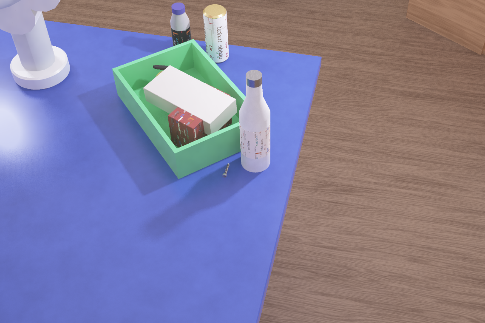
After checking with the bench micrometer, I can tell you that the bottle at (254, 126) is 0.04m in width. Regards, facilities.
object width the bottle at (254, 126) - 0.04m
